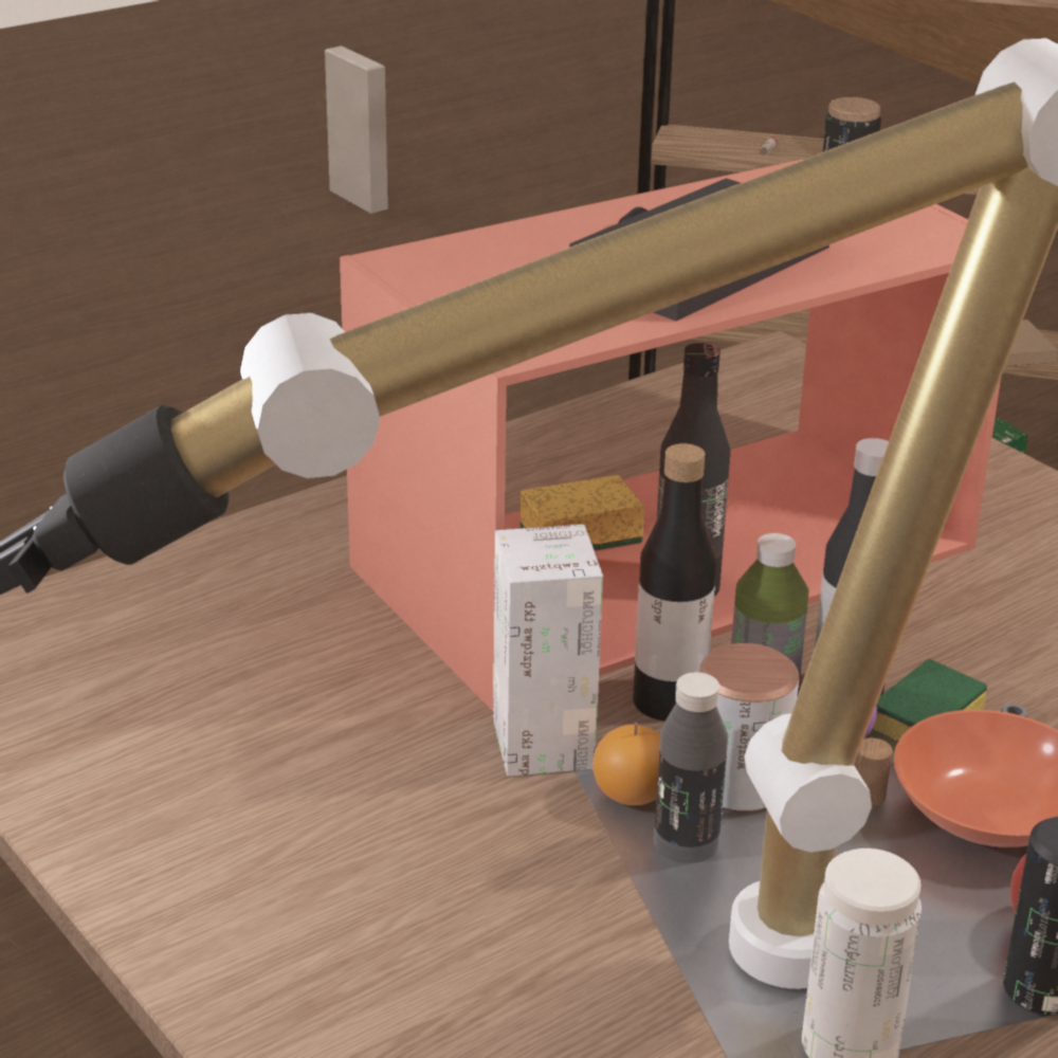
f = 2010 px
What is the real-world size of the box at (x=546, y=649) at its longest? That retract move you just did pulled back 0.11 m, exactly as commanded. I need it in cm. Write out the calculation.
Distance ≈ 154.2 cm
Edge pixels: (546, 773), (549, 527)
Size in the image = √((549 − 546)² + (773 − 527)²) = 246 px
Actual size = distance × size in the image / focal length = 154.2 × 246 / 2010 = 18.9 cm
